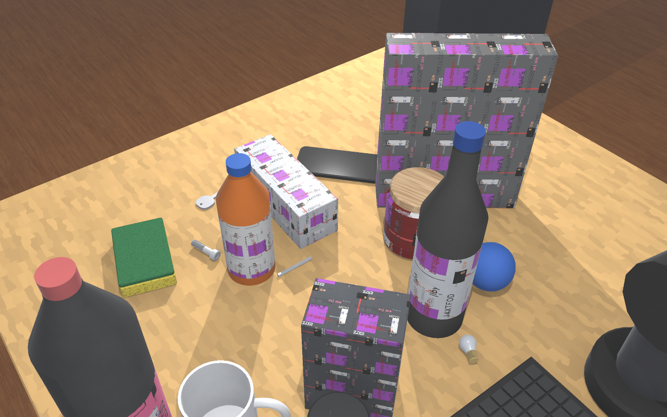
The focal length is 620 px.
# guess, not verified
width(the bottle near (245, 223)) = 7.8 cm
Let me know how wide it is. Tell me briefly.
It's about 6.5 cm across.
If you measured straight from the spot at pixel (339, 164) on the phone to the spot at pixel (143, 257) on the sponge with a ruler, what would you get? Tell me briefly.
Somewhere around 35.6 cm.
